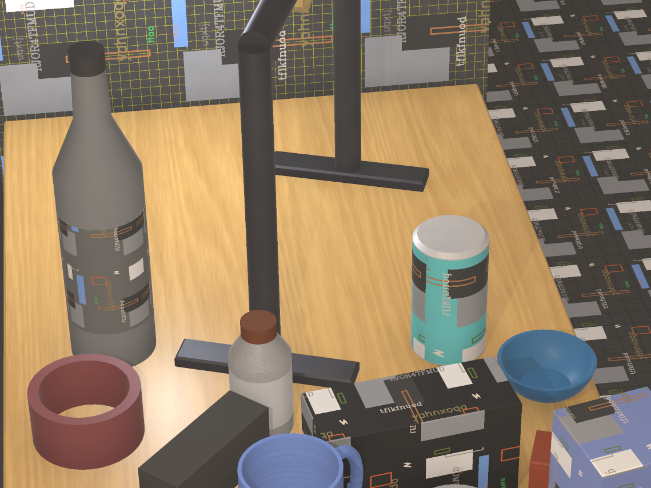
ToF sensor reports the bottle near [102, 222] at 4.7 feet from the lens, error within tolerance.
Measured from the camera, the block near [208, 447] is 4.5 feet away.
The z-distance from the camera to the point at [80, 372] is 4.8 feet.
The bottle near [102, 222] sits 4.7 feet from the camera.
